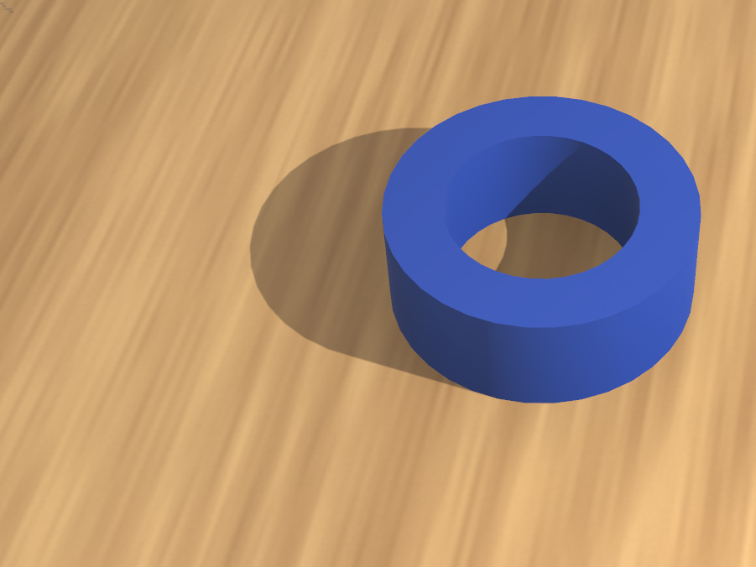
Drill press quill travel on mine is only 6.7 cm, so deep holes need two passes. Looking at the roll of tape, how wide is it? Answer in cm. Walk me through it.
Depth: about 26.3 cm
Edges: (386, 249), (697, 249)
Apparent size = 697 - 386 = 311 px
Focal length: about 1660 px
Real size = depth * apparent size / focal length = 26.3 * 311 / 1660 = 4.9 cm
